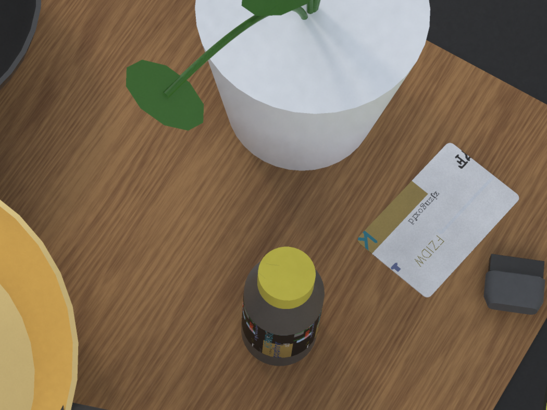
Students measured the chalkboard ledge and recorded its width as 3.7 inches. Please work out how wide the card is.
2.1 inches
